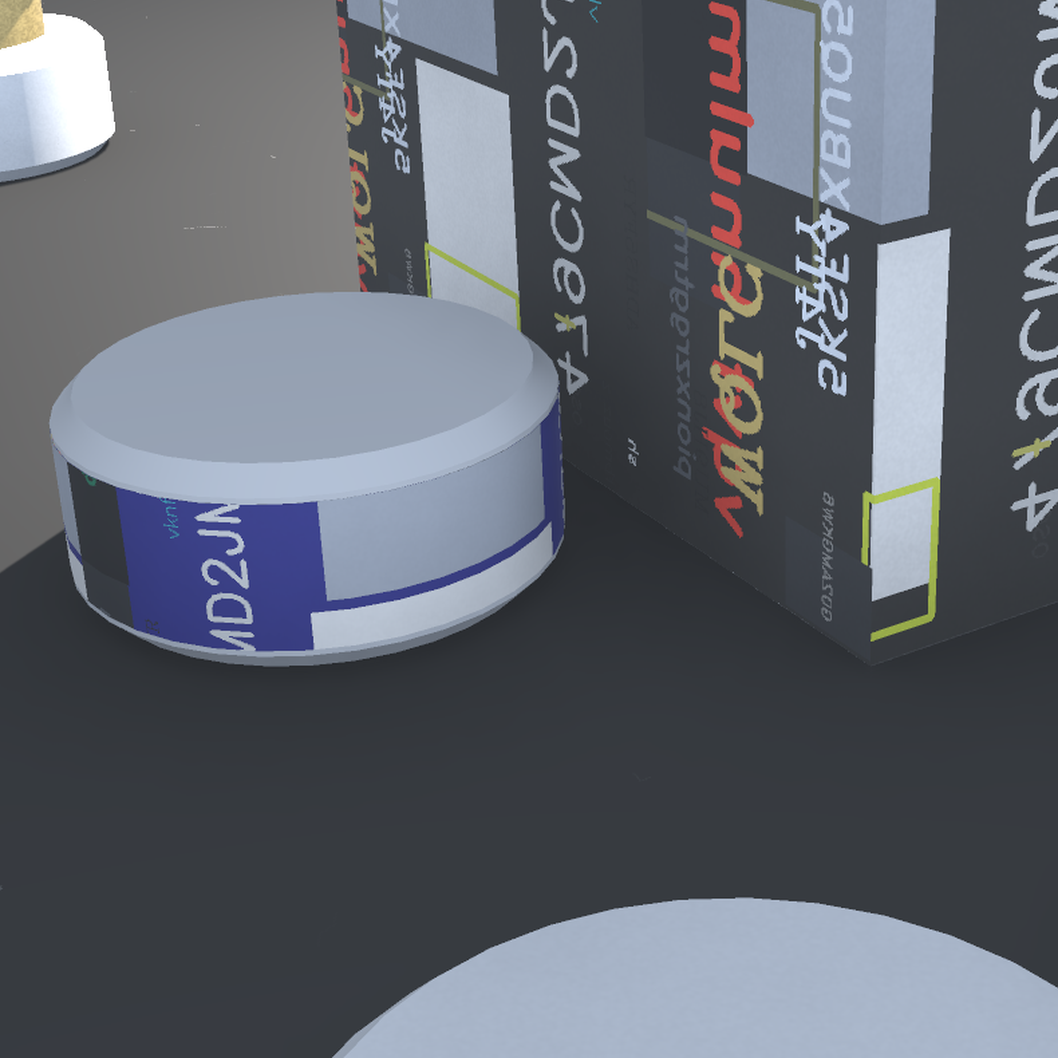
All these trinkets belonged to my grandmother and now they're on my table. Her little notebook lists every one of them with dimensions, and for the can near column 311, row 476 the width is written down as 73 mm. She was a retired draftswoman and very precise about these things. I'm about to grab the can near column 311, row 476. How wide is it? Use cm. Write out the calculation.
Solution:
Physical size: about 7.3 cm (given)
Answer: 7.3 cm
